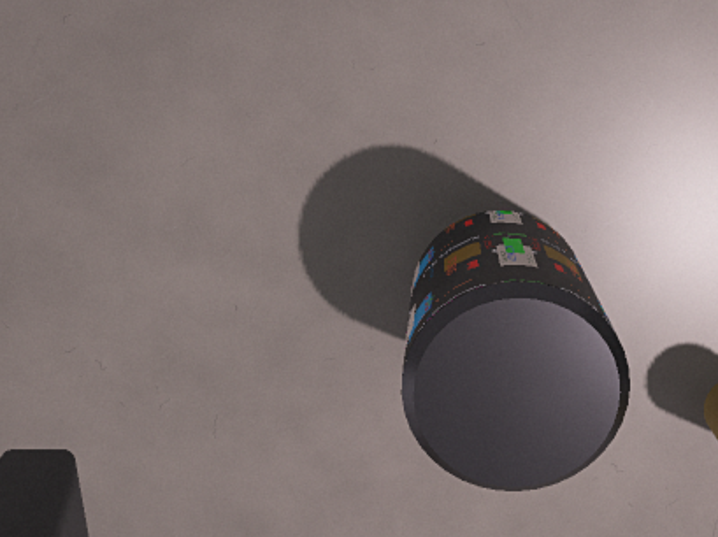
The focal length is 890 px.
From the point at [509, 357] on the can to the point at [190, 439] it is 19.6 centimetres.
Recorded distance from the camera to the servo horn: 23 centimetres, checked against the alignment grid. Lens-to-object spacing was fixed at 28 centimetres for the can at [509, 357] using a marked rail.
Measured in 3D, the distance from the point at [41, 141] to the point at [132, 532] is 19 centimetres.
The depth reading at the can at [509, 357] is 28 centimetres.
